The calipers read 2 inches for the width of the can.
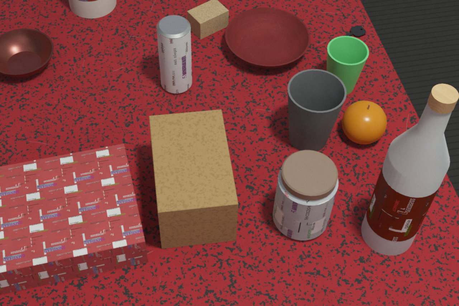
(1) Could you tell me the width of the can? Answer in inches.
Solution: 2 inches
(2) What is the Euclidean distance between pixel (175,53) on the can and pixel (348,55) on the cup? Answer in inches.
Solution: 11.6 inches
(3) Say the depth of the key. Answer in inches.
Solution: That's 47.9 inches.
